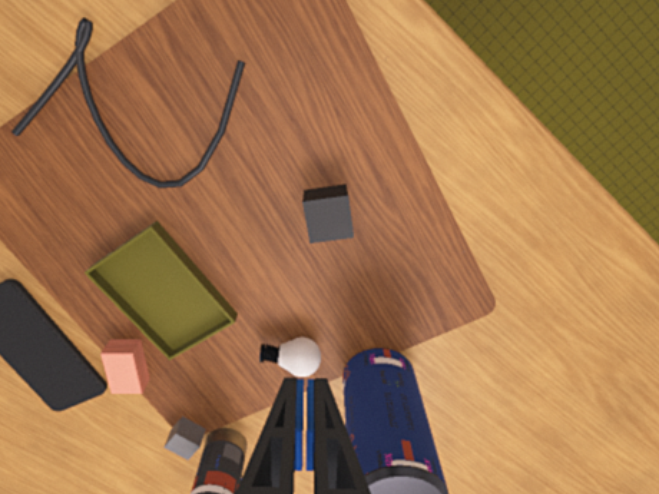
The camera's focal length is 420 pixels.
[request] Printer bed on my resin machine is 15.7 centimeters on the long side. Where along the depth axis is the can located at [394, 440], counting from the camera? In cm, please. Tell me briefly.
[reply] The range from the camera to the can located at [394, 440] is 30.6 centimeters.
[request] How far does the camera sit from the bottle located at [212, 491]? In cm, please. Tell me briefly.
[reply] The camera is separated from the bottle located at [212, 491] by 38.3 centimeters.
